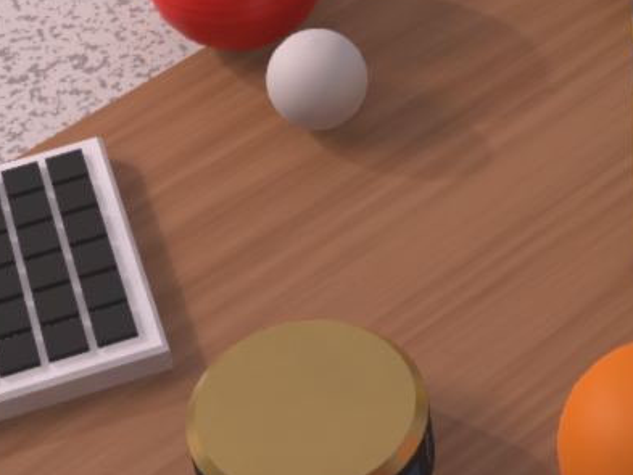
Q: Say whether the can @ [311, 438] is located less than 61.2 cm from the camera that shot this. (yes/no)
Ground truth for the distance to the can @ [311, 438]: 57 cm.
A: yes
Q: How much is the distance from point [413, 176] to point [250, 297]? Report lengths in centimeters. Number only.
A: 7.9
